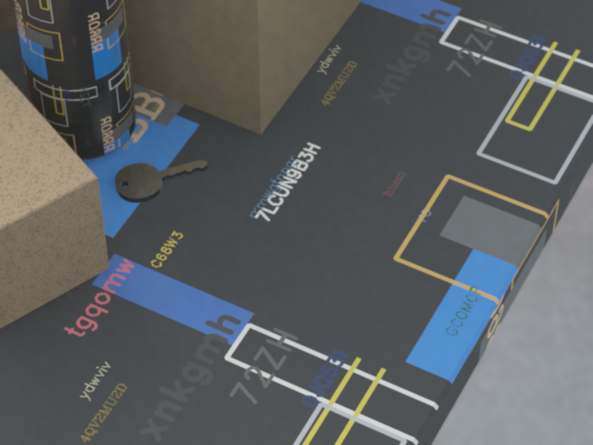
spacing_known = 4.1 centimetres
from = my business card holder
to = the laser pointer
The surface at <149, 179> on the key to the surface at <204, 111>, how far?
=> Around 5.7 centimetres.
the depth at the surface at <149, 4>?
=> Around 93.8 centimetres.
